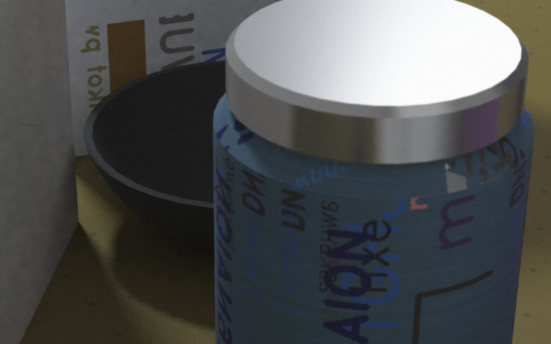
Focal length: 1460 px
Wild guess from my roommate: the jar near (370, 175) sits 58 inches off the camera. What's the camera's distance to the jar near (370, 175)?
about 12 inches

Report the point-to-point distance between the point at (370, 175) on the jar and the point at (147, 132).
about 9 inches

